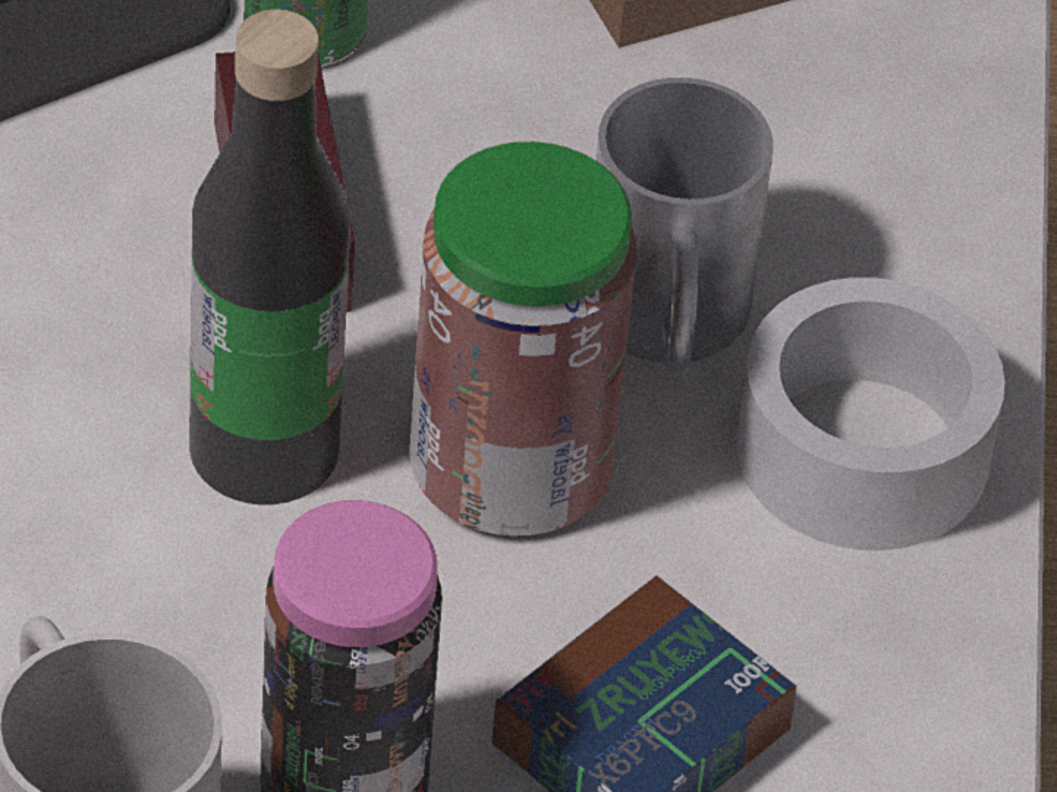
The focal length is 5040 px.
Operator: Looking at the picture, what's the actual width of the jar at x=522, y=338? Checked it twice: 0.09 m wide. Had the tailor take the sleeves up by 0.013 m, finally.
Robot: 0.09 m.
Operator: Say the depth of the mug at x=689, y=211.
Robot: 2.25 m.
